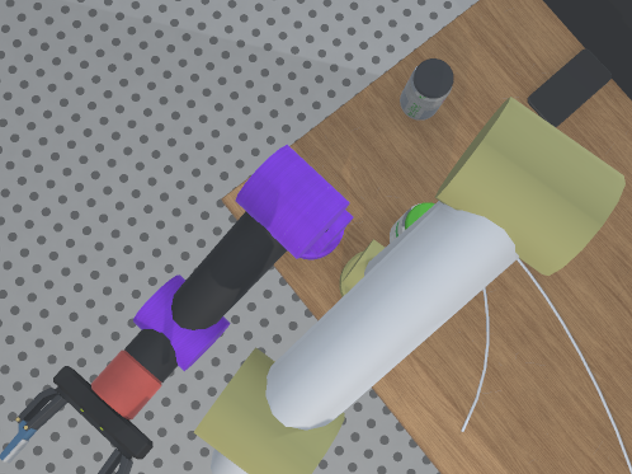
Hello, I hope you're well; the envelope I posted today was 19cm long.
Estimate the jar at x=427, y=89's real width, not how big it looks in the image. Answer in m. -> 0.064 m
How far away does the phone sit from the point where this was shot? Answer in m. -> 1.262 m
